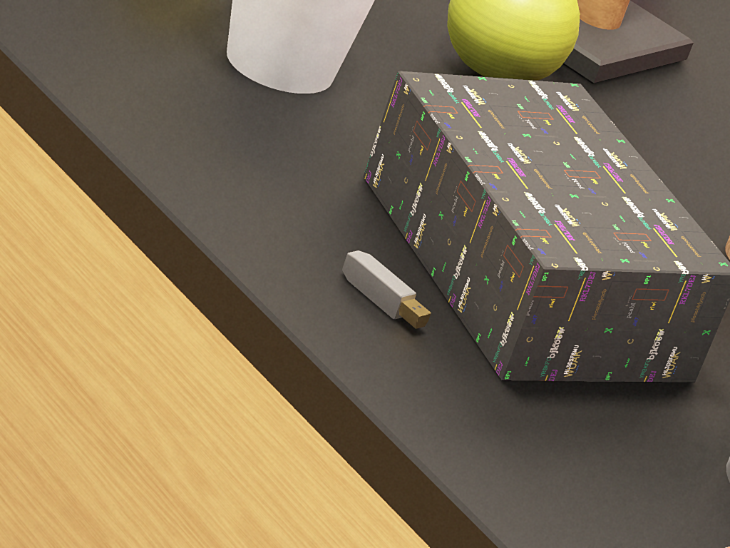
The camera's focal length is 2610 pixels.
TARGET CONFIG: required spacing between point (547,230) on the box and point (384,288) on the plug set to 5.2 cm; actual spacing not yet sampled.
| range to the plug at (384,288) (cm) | 117.2 |
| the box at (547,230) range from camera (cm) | 115.3 |
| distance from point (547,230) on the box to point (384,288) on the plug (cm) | 7.9 |
